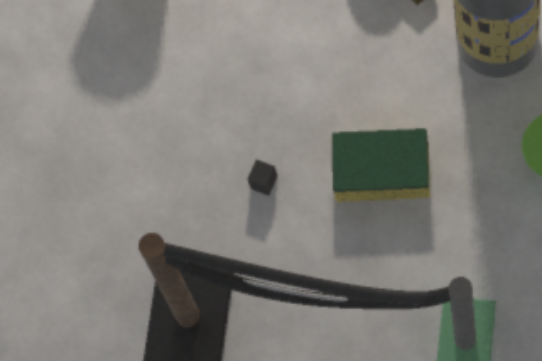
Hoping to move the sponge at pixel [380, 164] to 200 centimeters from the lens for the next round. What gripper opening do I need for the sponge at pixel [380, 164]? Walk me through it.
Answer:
Distance ≈ 234.8 cm
Edge pixels: (334, 167), (428, 163)
Span in the image = sqrt((428 - 334)^2 + (167 - 163)^2) = 94 px
Focal length ≈ 2310 px
Actual span = distance * span in the image / focal length = 234.8 * 94 / 2310 = 9.6 cm
